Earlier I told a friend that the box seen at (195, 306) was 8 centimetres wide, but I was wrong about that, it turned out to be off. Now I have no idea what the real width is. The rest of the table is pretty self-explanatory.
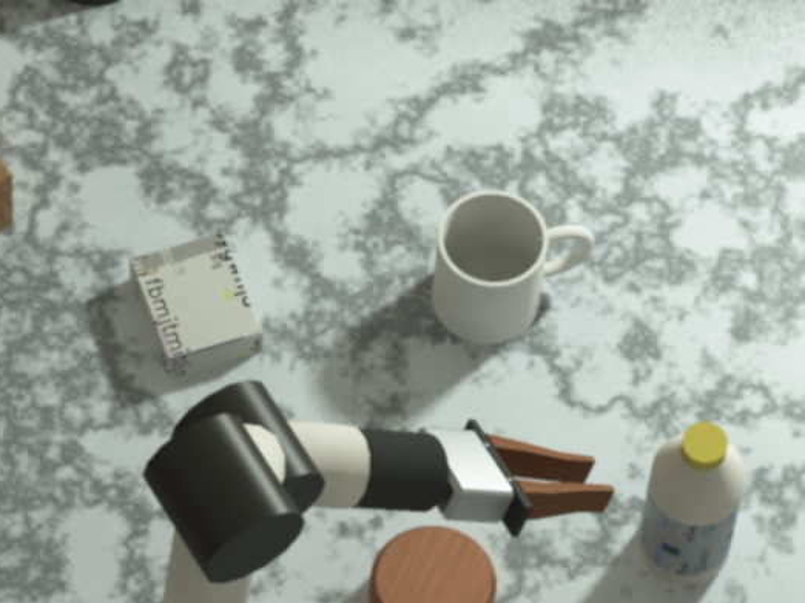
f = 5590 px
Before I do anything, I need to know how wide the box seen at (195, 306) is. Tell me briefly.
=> Something like 7 centimetres.
